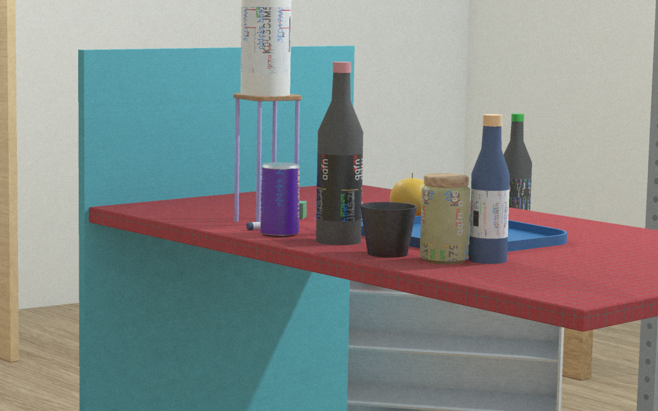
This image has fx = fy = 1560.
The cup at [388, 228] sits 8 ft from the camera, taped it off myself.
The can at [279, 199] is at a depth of 9 ft.
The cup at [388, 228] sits 8 ft from the camera.
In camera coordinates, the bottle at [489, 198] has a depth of 8 ft.
